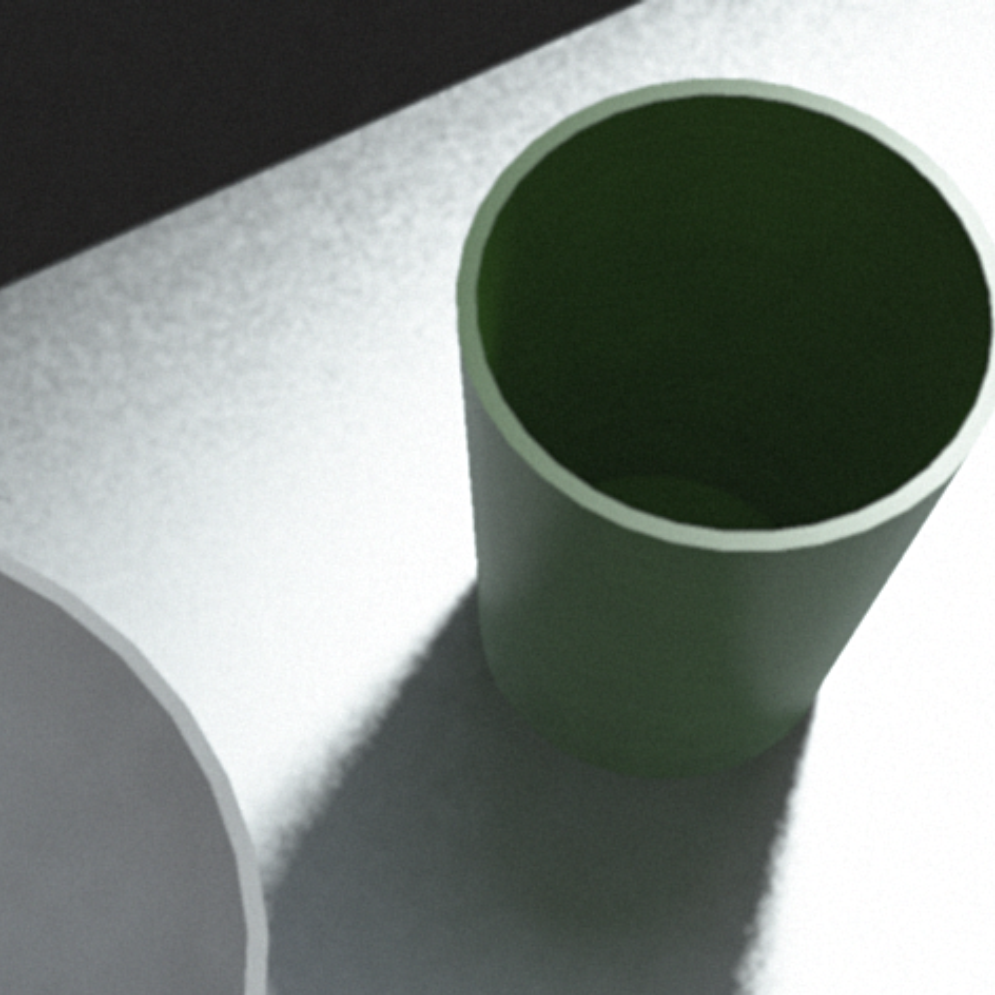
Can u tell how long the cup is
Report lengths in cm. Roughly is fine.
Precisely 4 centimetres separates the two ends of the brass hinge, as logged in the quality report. close to 11 centimetres
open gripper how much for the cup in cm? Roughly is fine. Around 8 centimetres across.
